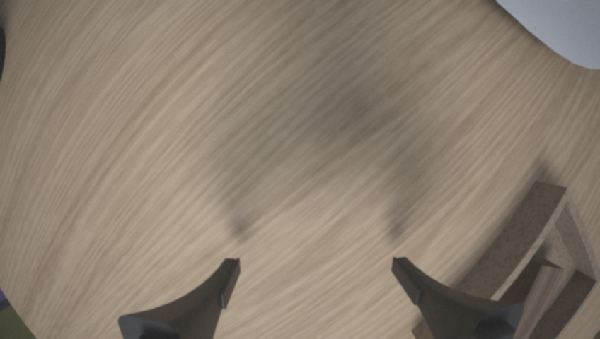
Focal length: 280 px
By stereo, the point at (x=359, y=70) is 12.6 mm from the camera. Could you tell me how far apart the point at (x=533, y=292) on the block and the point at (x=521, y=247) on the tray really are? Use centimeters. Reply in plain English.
4.1 centimeters or so.

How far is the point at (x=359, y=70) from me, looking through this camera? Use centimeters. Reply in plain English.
About 12.6 centimeters, going by the photo. Is 12.6 mm a typo?

